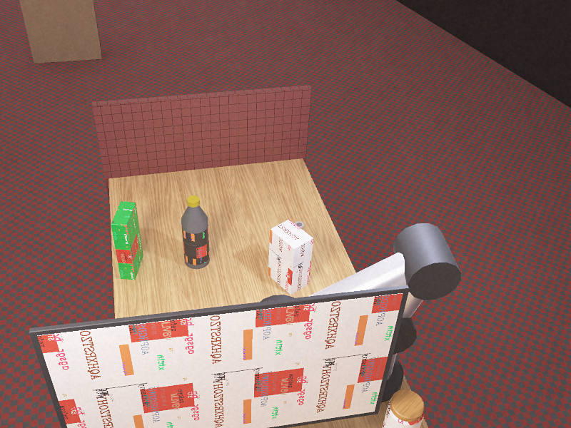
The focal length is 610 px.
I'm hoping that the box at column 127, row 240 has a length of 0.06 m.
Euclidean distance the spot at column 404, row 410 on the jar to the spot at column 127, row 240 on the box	0.73 m
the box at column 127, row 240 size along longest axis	0.2 m
